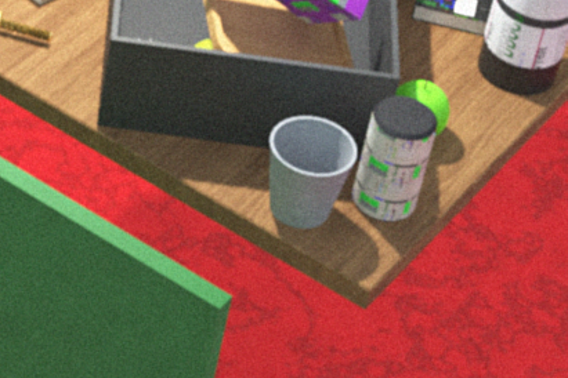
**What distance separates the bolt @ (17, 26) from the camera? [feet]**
About 9.4 feet from the camera.

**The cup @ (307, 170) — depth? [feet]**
That's 8.9 feet.

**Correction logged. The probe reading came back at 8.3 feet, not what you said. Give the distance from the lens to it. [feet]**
Depth: 8.3 feet.

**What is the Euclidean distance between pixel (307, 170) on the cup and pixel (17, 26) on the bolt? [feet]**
It comes to 1.1 feet.

